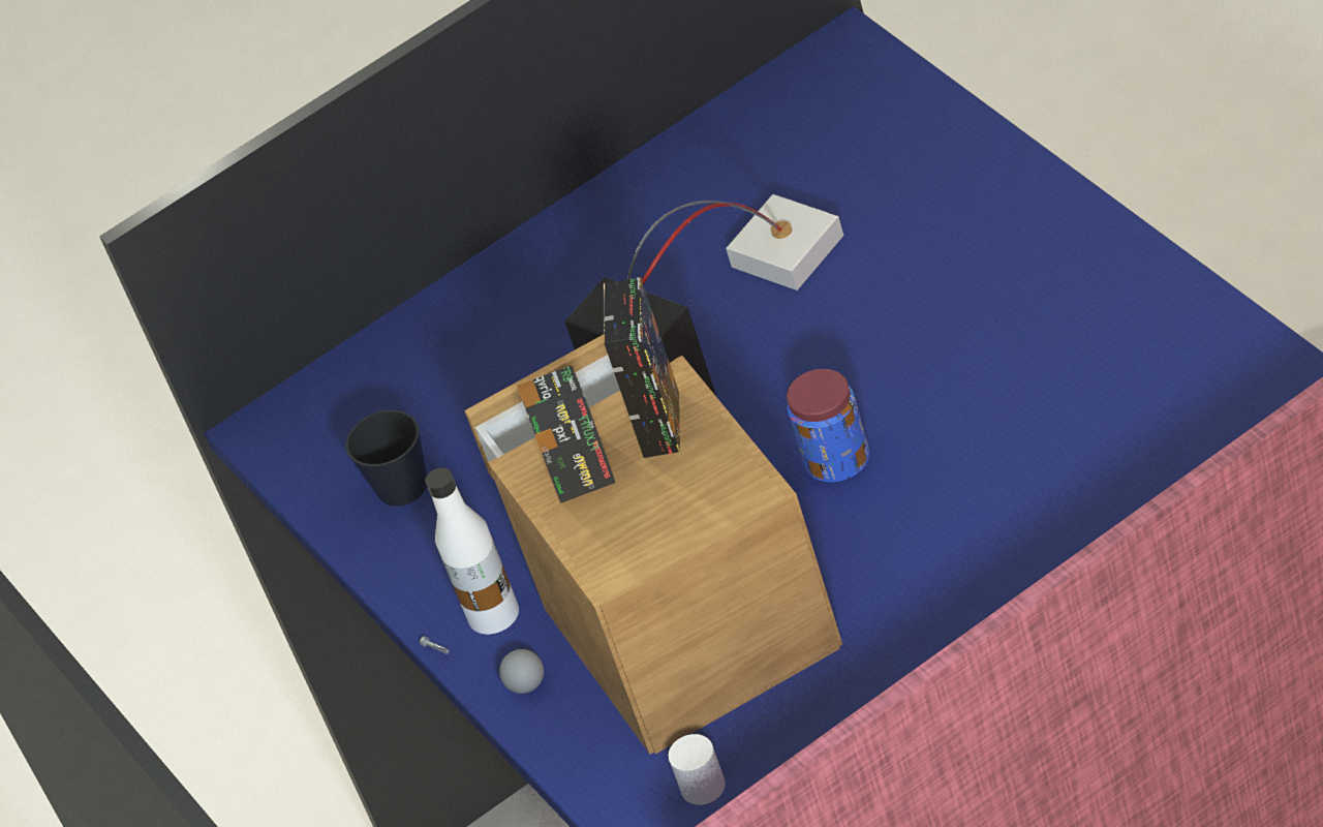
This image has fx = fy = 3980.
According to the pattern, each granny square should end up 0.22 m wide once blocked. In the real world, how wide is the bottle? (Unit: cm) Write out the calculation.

Depth ≈ 438.9 cm
Opposite edges: (442, 560), (492, 540)
Span in the image = sqrt((492 - 442)^2 + (560 - 540)^2) = 54 px
True span = depth * span in the image / focal length = 438.9 * 54 / 3980 = 6.0 cm
